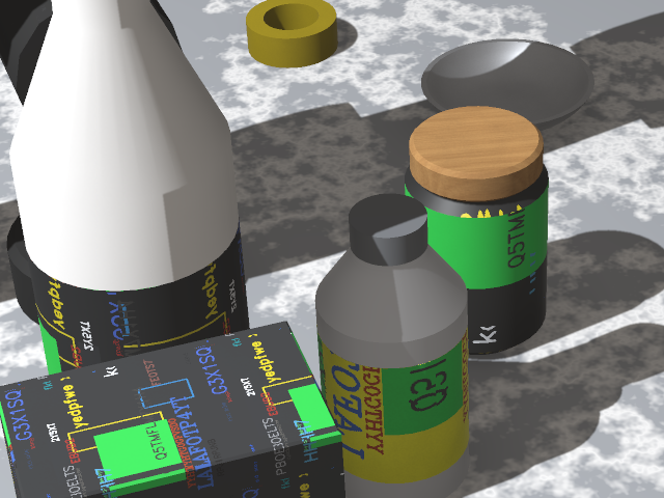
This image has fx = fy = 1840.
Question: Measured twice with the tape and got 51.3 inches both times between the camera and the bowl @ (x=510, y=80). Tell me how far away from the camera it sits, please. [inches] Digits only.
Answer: 51.3

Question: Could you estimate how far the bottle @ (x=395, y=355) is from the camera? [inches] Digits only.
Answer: 35.4

